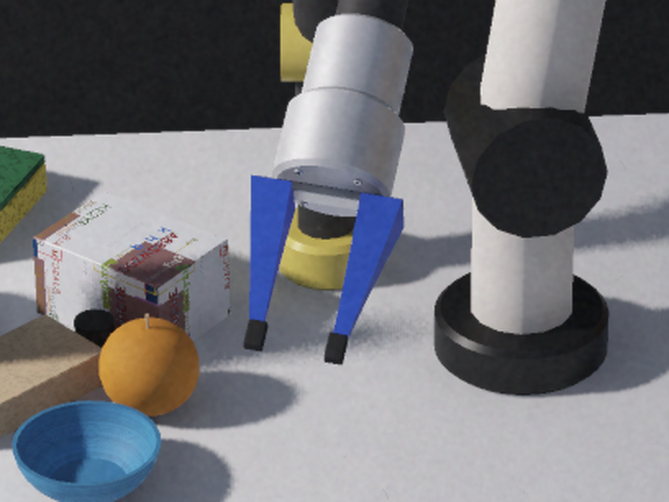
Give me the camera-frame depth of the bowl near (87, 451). 8ft.
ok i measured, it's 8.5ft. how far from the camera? 8.5ft.
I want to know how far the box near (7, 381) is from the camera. 8.6ft.
